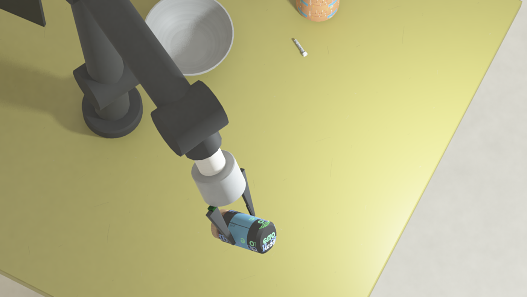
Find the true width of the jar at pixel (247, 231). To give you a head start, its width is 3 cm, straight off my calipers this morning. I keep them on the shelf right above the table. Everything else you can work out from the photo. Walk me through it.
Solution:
Real size = 3.0 cm, as given
So the width is 3.0 cm.
